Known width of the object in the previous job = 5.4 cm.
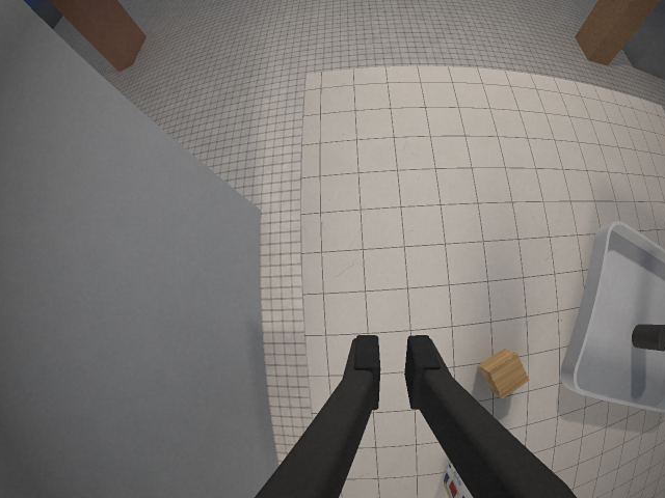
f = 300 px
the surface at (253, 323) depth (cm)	87.7
